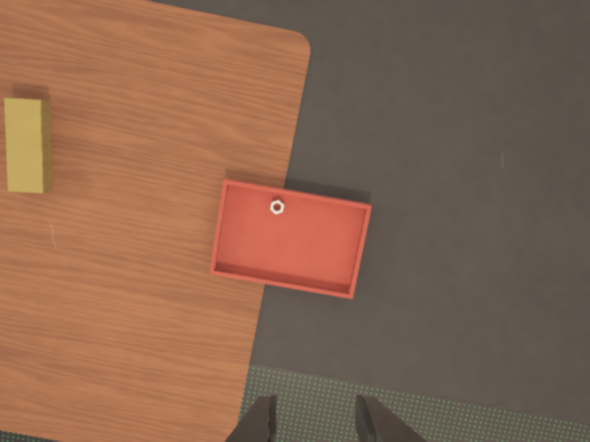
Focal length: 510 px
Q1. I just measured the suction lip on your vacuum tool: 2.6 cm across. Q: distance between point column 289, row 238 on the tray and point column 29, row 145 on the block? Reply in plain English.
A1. Close to 21.1 cm.

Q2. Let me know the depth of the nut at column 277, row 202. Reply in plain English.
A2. Depth: 39.8 cm.

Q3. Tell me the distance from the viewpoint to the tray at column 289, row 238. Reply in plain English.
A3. Around 40.8 cm.

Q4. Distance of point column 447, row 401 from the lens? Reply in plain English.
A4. Close to 130 cm.

